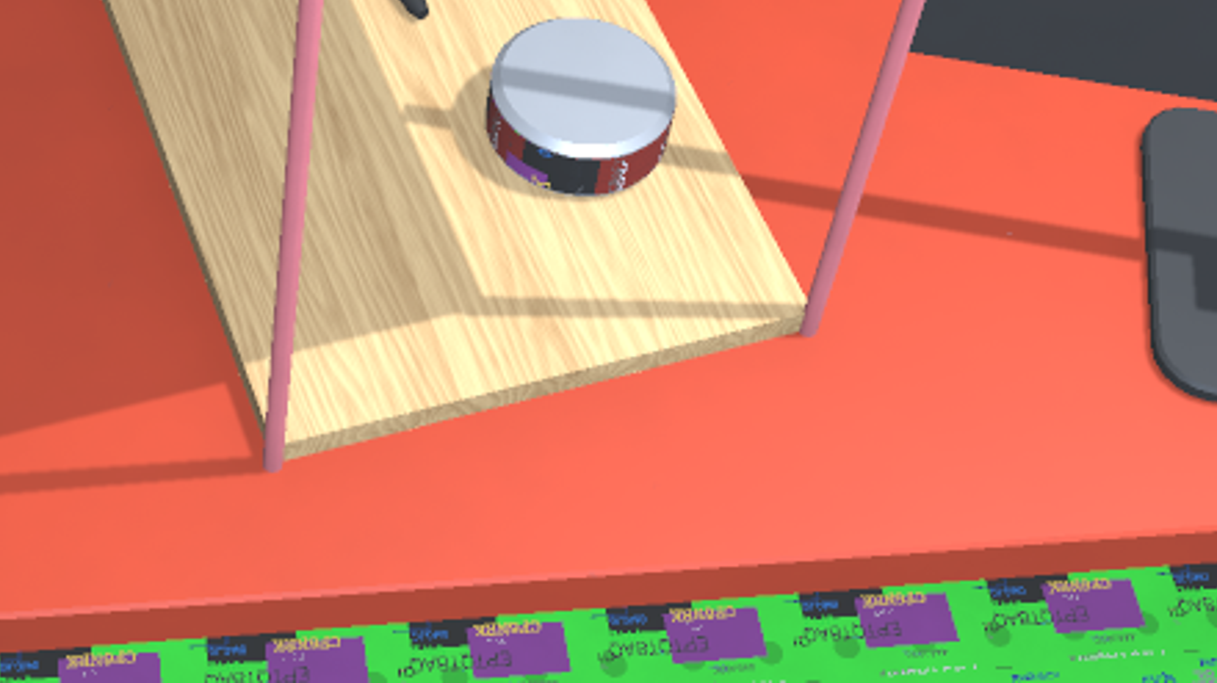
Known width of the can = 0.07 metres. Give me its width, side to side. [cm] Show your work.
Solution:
Physical size: about 7.0 cm (given)
So the width is 7.0 cm.
